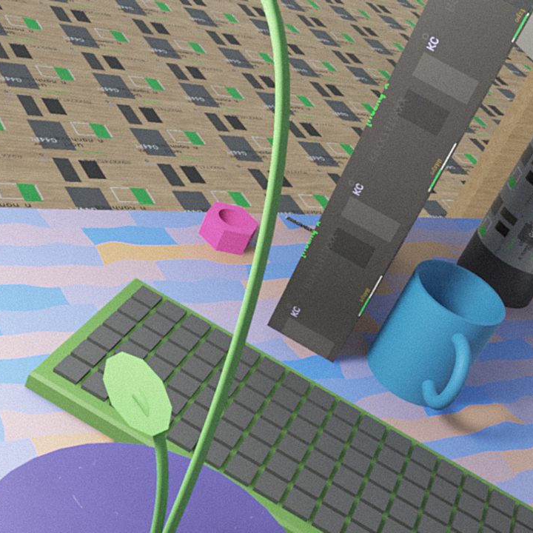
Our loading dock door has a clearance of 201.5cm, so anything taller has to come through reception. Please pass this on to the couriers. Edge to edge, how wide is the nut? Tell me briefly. That'd be about 3.9cm.
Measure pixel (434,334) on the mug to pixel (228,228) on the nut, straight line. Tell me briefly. Looks like 18.4cm.
